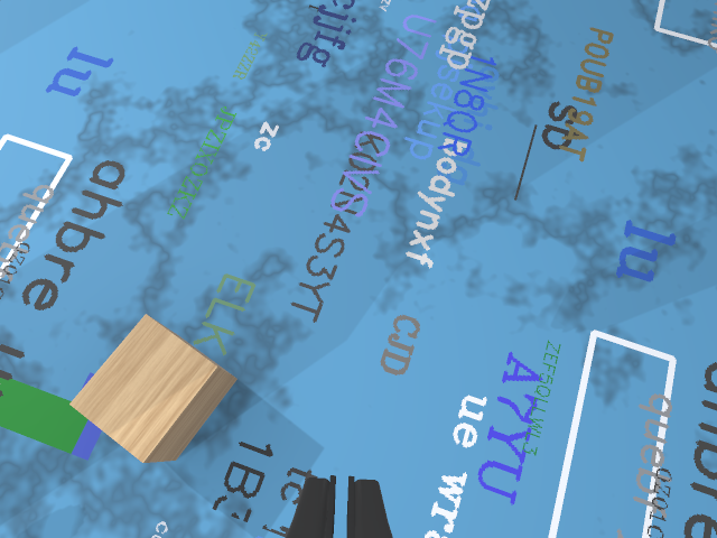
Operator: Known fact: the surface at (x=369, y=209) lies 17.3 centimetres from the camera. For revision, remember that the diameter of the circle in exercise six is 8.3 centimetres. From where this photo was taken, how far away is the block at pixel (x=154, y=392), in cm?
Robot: ~12.9 centimeters
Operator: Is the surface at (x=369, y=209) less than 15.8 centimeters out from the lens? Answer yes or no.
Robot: no
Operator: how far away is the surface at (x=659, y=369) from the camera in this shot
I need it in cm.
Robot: ~15.8 centimeters
